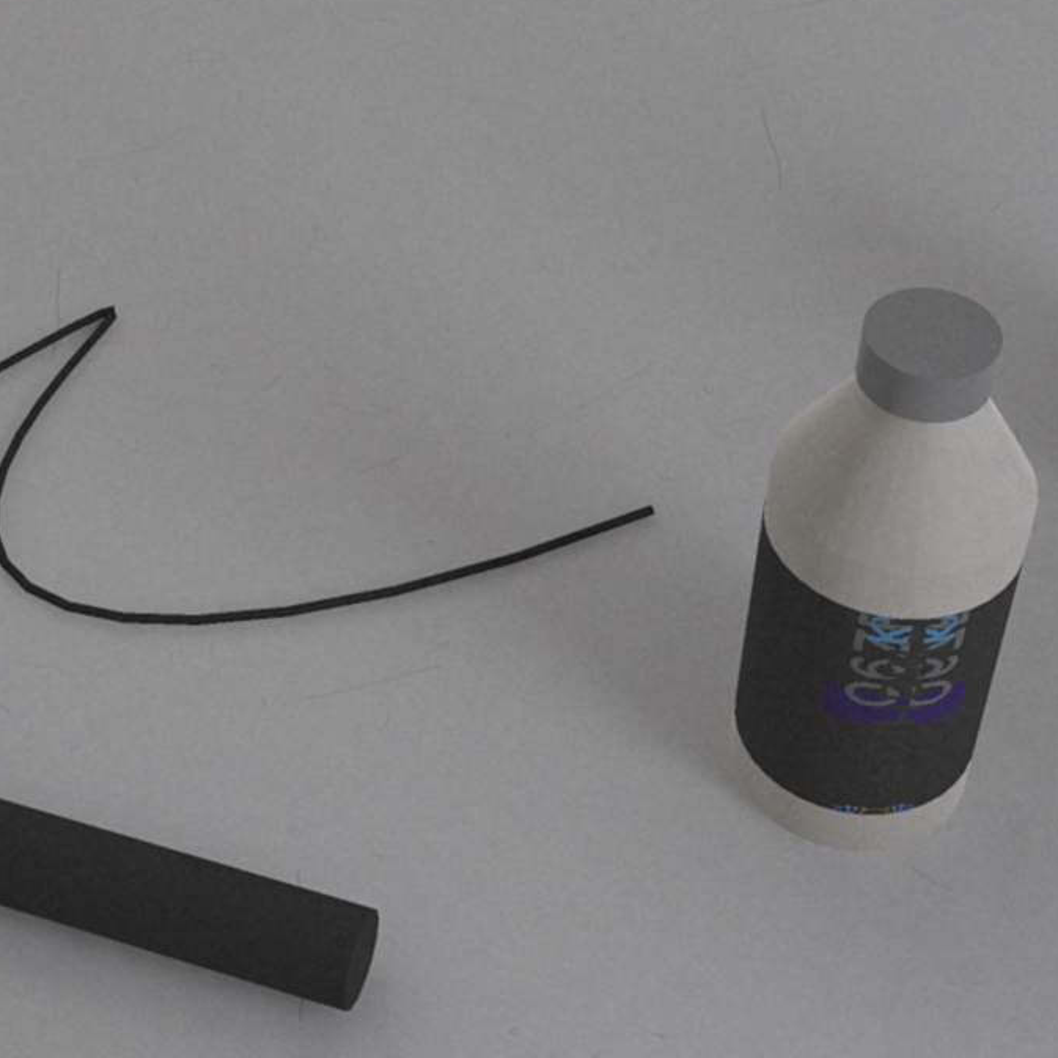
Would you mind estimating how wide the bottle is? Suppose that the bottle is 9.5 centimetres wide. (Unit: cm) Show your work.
True span ≈ 9.5 cm, as given
So the width is 9.5 cm.
